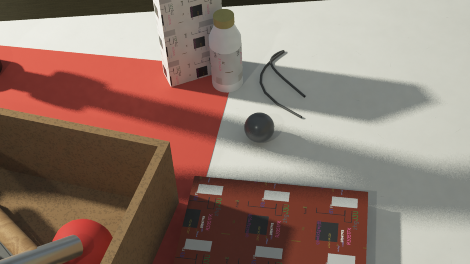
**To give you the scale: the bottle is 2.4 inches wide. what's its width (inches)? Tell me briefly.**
2.4 inches wide.

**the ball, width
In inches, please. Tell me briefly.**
2.2 inches wide.

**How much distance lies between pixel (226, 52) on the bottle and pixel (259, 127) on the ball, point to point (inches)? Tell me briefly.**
6.6 inches

